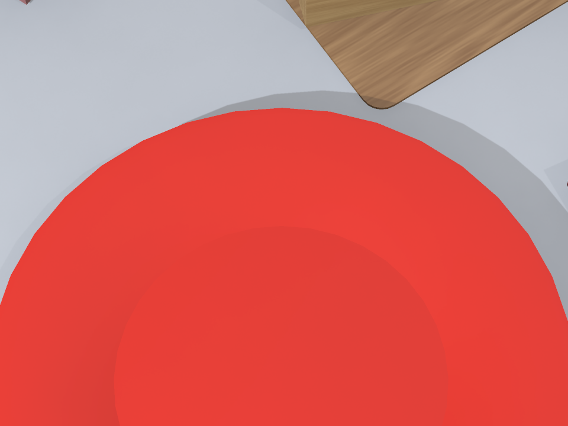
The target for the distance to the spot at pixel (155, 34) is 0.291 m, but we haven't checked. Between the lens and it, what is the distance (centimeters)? 90.2 centimeters
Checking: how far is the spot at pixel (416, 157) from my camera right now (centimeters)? 85.8 centimeters
